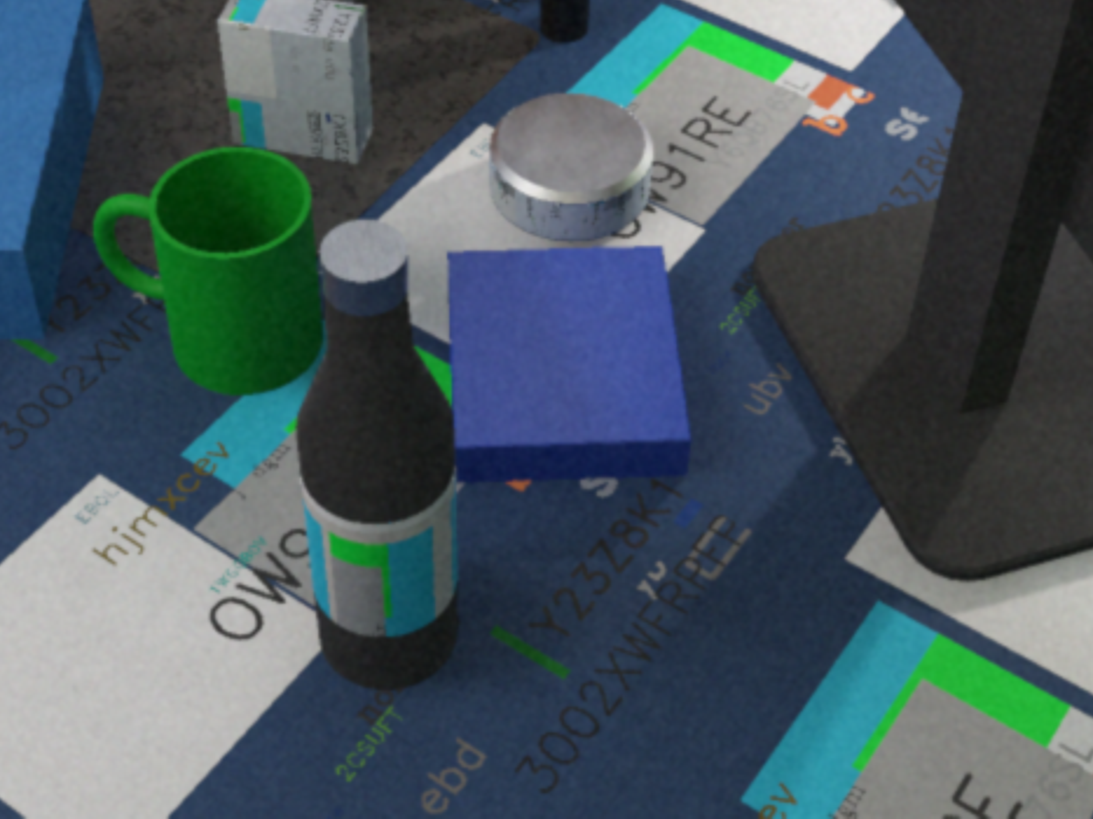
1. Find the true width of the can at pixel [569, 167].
Probably around 0.083 metres.
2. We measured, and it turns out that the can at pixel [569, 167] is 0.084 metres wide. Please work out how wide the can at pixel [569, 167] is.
It's 0.084 metres.
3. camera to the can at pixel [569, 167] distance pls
The camera is 0.988 metres from the can at pixel [569, 167].
